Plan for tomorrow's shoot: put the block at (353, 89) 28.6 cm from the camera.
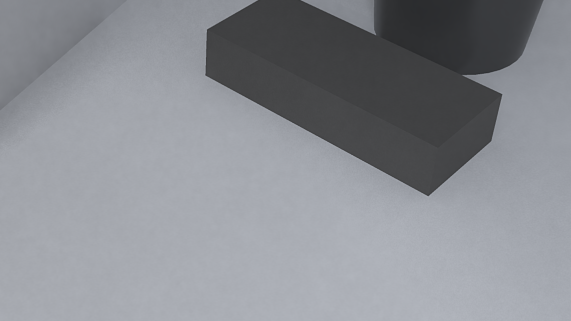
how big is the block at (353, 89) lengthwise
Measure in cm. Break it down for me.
Depth ≈ 36.1 cm
Edges: (212, 27), (479, 151)
Size in pixels = √((479 − 212)² + (151 − 27)²) = 294 px
Focal length ≈ 1080 px
True size = depth × size in pixels ÷ focal length = 36.1 × 294 ÷ 1080 = 9.8 cm
